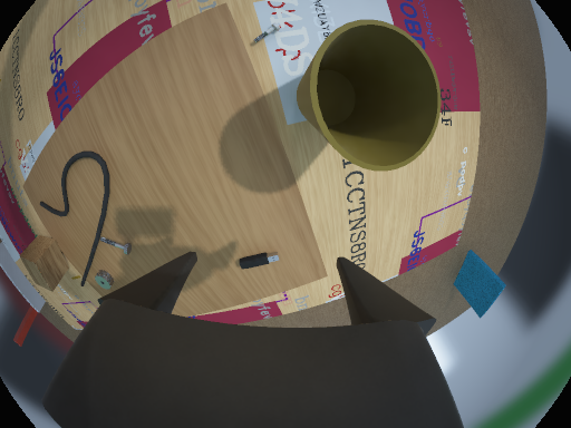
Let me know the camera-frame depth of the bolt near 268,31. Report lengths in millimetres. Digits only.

117

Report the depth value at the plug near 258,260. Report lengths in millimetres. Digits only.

218

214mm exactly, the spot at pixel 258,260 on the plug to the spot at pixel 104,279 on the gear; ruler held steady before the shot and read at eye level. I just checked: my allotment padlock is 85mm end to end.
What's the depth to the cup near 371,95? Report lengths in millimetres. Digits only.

123

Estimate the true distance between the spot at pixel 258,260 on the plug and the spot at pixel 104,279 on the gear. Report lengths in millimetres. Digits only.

214

